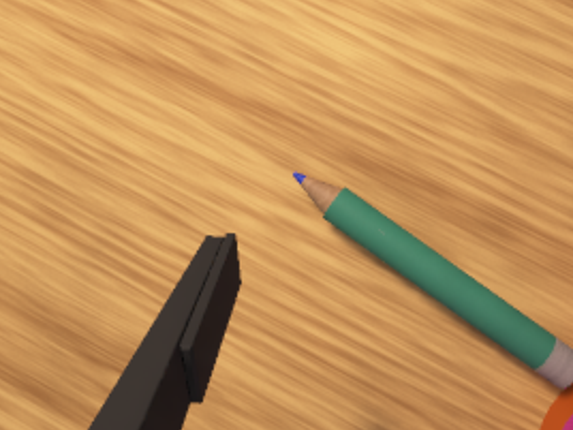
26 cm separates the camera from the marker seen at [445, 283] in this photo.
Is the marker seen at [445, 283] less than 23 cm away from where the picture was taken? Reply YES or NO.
NO
